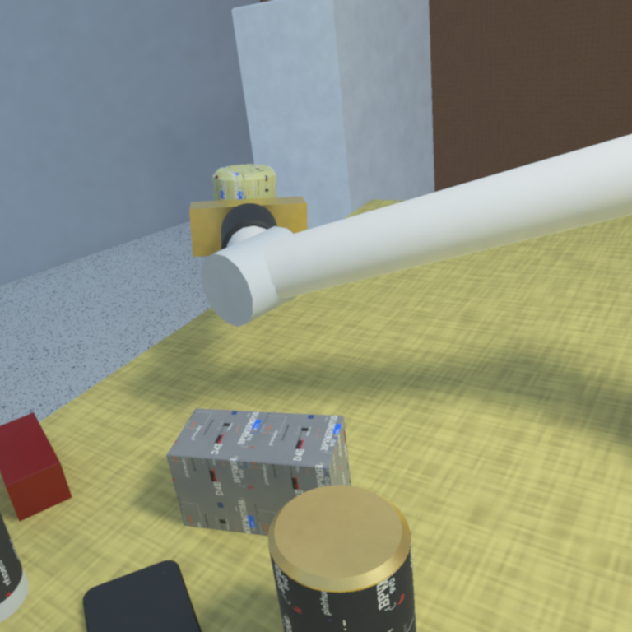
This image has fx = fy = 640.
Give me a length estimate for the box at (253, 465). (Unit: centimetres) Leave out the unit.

13.8

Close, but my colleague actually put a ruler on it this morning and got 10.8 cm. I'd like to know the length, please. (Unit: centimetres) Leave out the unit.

10.8

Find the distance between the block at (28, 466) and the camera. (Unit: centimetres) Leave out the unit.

43.5

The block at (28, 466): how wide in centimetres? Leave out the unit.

3.7

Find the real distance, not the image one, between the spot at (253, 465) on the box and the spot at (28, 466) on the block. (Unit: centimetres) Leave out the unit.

16.8

